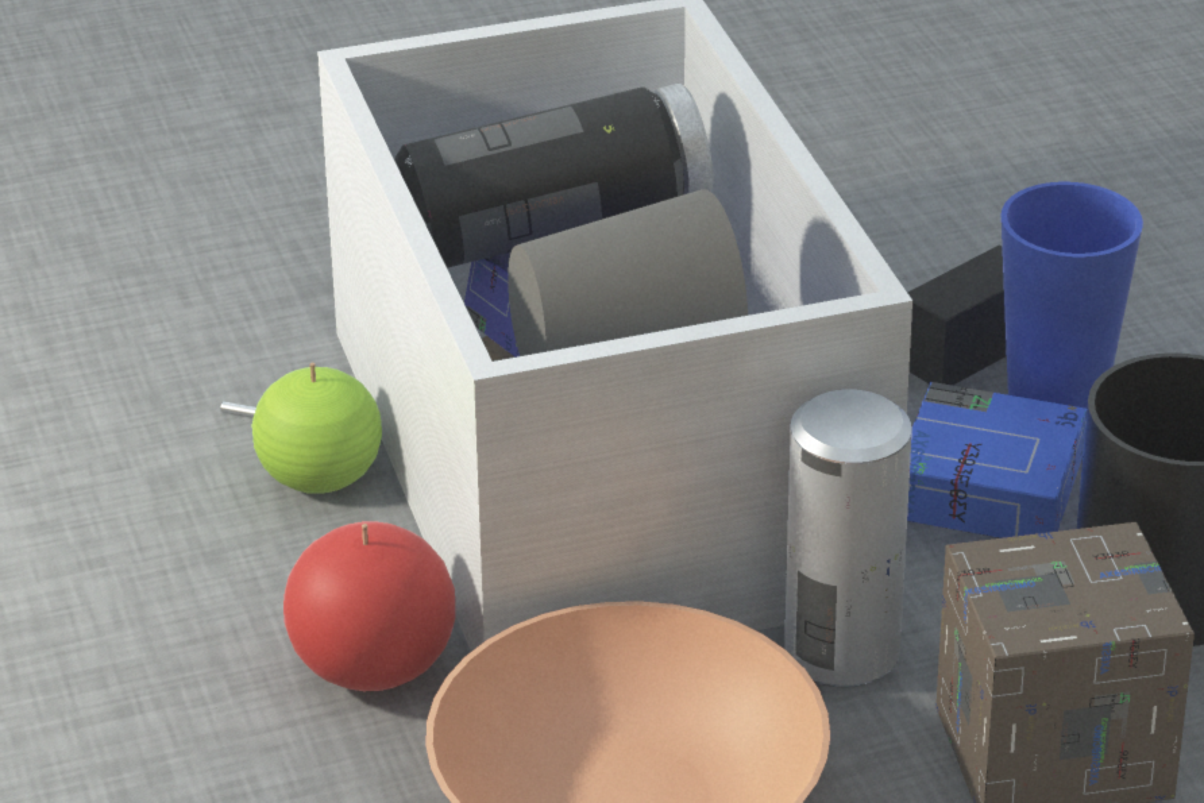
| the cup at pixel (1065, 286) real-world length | 11 centimetres |
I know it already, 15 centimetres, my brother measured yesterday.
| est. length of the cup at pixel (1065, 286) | 15 centimetres |
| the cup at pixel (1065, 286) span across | 8 centimetres |
